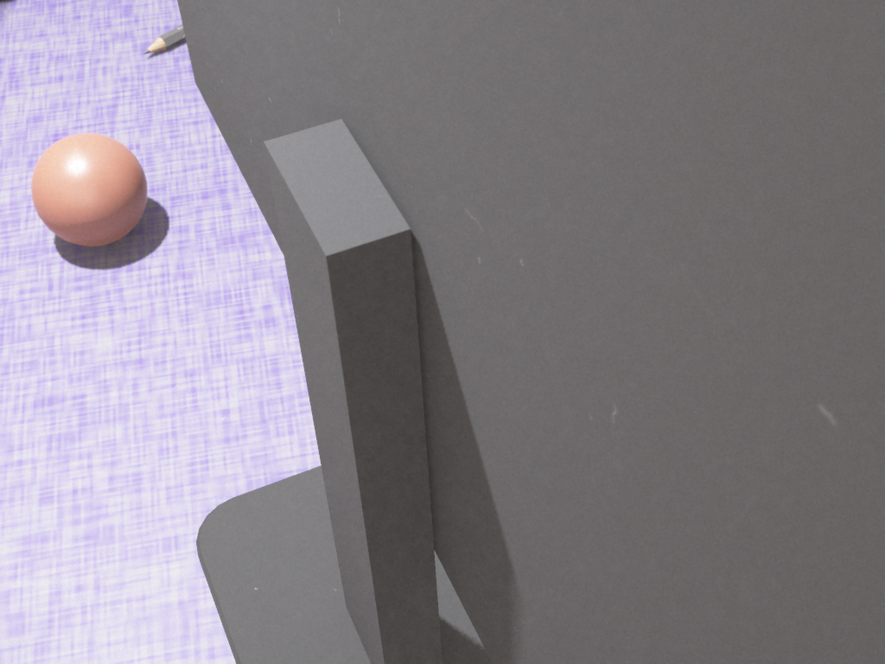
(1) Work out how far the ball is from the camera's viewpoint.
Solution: 714 mm
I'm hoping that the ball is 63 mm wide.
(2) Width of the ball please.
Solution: 65 mm
